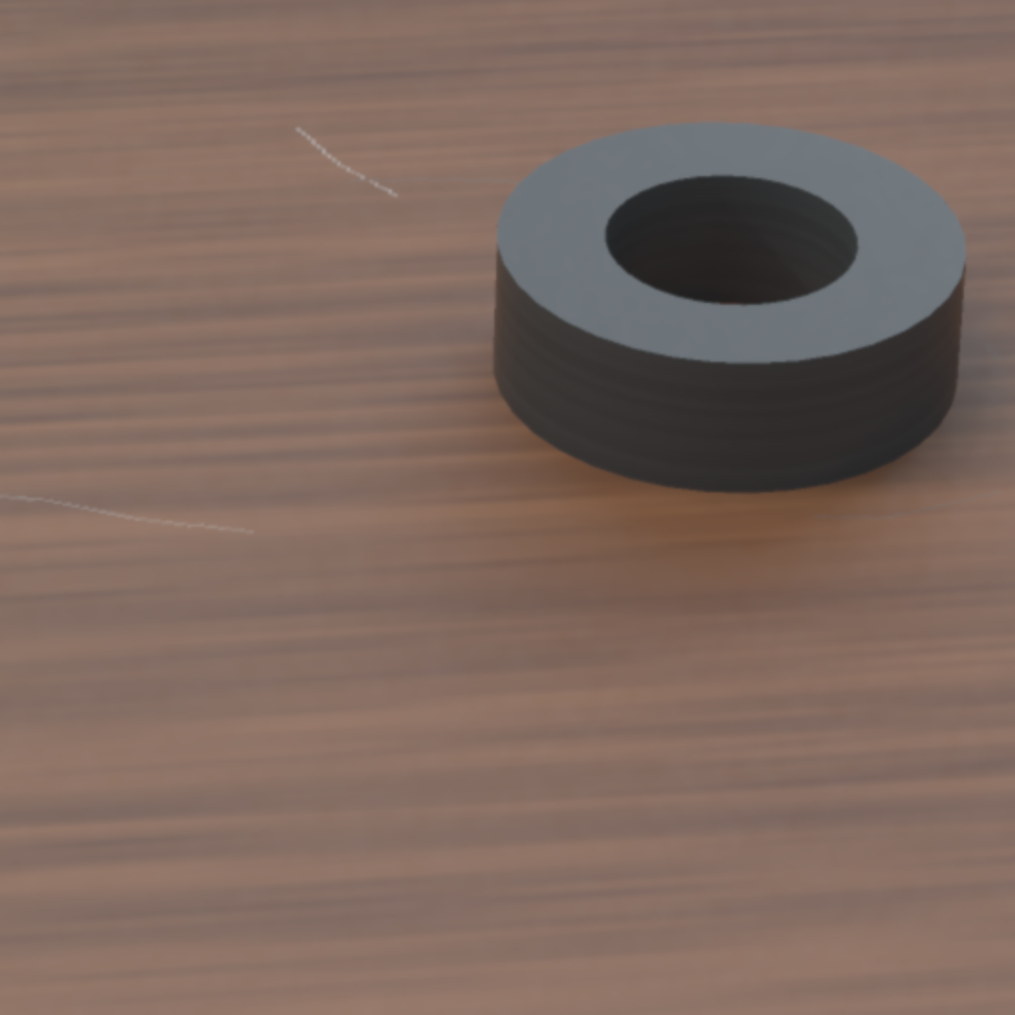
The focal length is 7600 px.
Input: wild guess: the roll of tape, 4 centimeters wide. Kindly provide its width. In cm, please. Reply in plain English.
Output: 6 centimeters, roughly.
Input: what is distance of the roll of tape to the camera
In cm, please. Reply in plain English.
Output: Its depth is about 93 centimeters.
